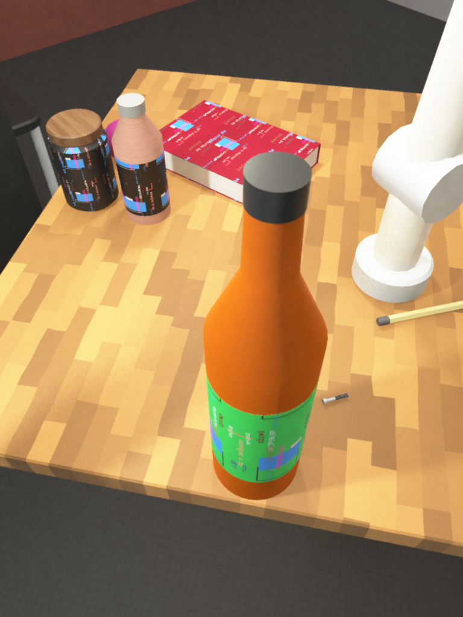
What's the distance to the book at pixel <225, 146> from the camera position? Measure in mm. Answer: 710
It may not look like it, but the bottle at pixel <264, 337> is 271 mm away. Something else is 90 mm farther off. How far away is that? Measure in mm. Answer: 361
